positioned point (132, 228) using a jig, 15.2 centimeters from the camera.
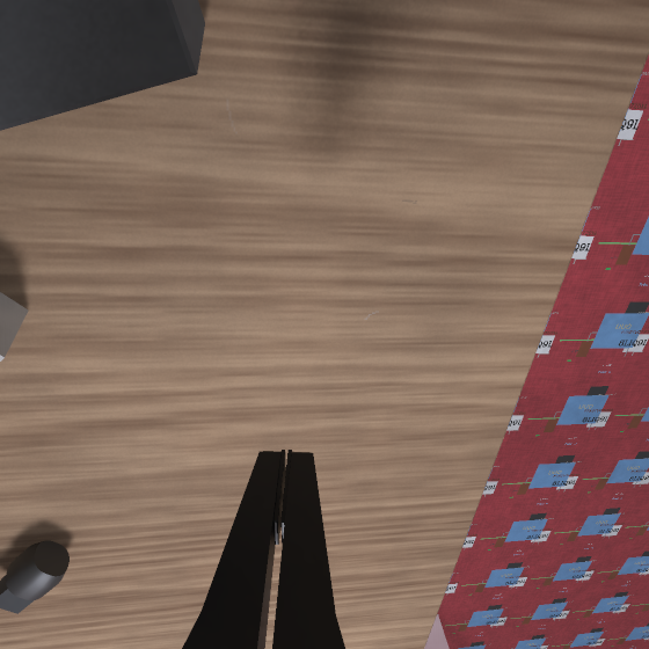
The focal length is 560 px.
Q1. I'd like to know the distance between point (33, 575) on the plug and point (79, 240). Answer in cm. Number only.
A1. 13.1

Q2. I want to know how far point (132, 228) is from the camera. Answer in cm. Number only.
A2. 15.2

